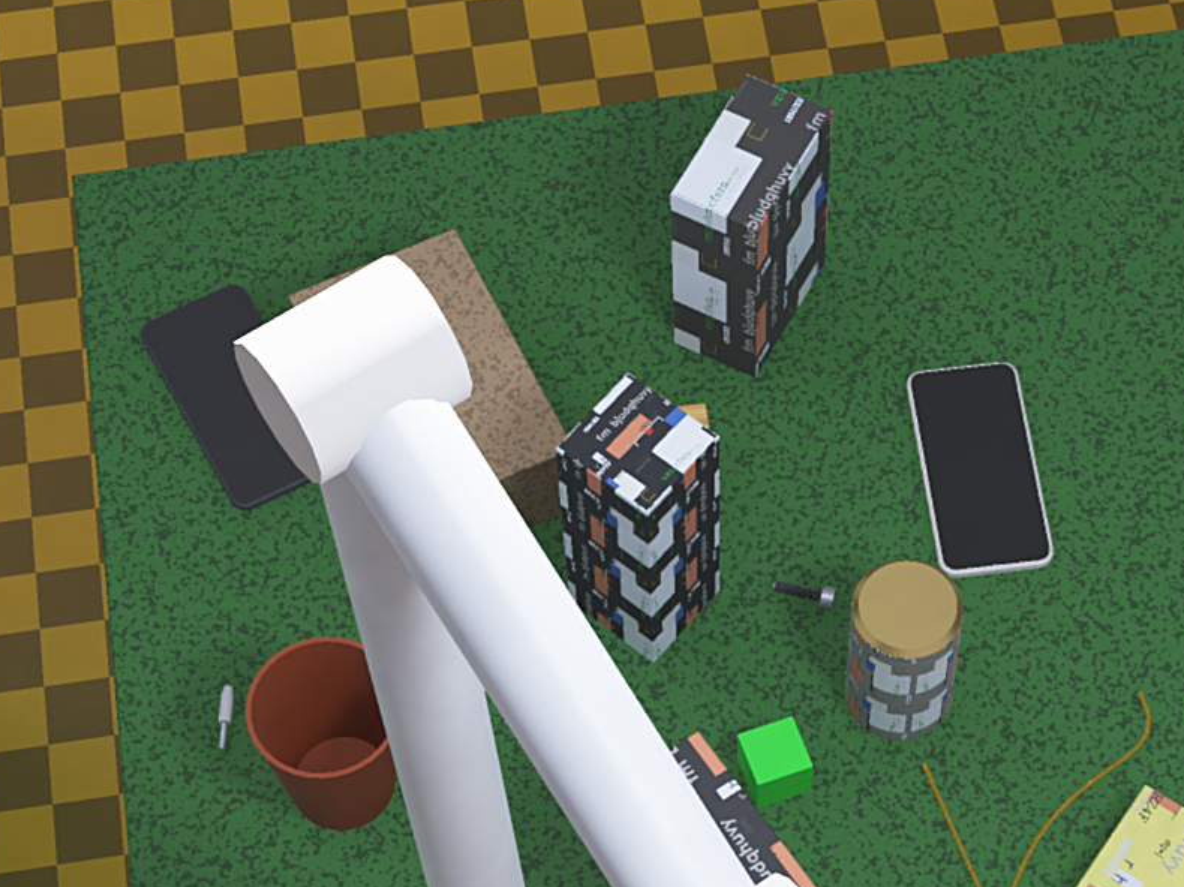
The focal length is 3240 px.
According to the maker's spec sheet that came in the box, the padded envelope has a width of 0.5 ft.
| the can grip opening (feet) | 0.2 |
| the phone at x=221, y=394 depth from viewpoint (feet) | 6.9 |
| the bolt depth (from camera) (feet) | 6.7 |
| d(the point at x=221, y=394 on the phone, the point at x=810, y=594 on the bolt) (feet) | 1.3 |
